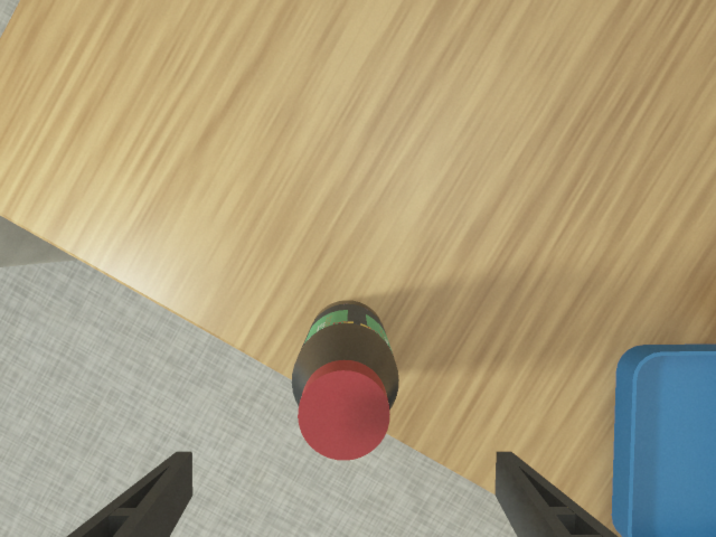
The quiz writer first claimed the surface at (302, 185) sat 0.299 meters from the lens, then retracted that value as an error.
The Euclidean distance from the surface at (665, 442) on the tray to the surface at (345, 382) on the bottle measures 0.228 meters.
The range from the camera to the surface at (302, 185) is 0.268 meters.
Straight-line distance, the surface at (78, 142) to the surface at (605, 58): 0.294 meters.
